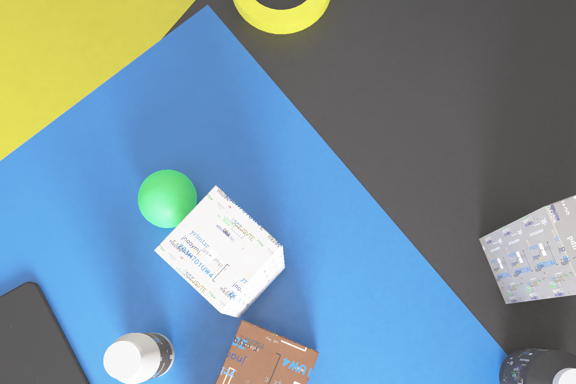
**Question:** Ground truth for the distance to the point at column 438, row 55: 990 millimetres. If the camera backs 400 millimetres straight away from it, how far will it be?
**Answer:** Going by the figure you gave, it's 1390 millimetres.

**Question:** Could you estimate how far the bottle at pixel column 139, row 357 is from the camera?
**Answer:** 753 millimetres.

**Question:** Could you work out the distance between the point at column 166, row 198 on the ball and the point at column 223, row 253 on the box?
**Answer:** It comes to 212 millimetres.

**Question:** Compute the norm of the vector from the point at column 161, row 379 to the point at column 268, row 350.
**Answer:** Straight line: 159 millimetres.

